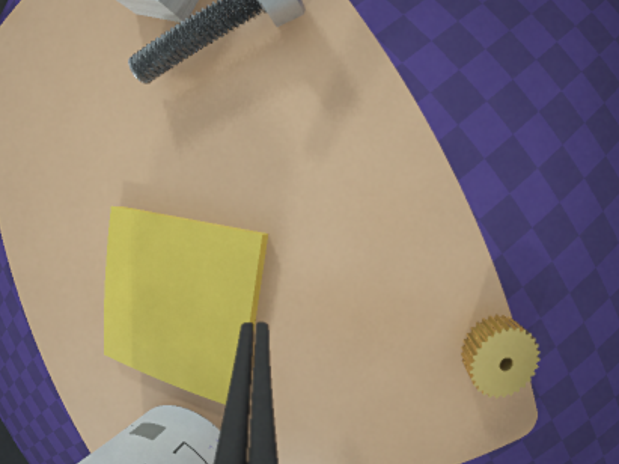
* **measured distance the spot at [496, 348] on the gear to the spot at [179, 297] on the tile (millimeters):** 155
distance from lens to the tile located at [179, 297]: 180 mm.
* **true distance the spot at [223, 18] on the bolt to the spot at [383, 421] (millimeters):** 224
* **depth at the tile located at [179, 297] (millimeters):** 180
